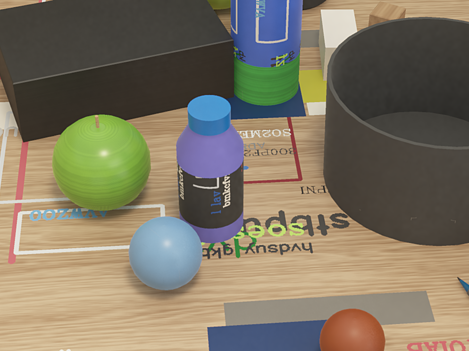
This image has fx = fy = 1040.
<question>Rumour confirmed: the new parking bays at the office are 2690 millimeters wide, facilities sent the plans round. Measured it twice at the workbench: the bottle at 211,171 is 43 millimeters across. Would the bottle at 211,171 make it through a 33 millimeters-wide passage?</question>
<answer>nope</answer>
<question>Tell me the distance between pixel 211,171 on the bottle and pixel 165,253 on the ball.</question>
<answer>62 millimeters</answer>
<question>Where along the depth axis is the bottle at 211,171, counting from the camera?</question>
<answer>659 millimeters</answer>
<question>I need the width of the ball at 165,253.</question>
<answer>46 millimeters</answer>
